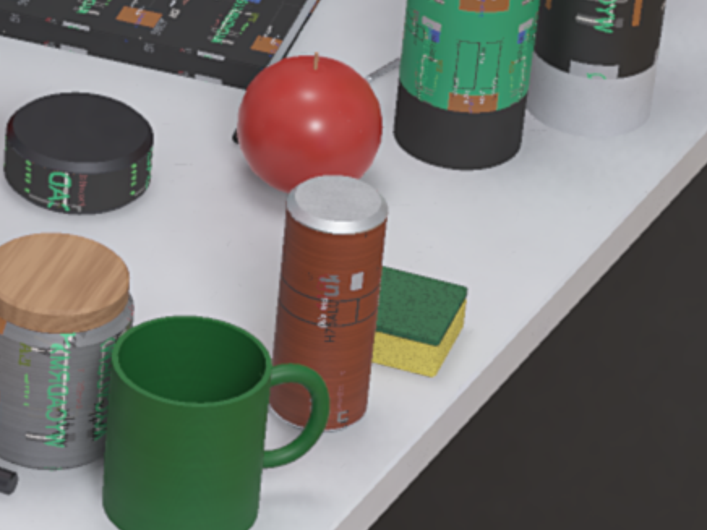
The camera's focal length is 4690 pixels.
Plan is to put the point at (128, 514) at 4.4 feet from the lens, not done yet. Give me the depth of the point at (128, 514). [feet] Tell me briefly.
Looks like 7.9 feet.
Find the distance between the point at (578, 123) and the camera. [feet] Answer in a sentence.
It's roughly 9.1 feet from the lens.
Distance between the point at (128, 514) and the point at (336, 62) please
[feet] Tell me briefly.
About 1.3 feet apart.
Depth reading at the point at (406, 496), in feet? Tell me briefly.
Around 12 feet.
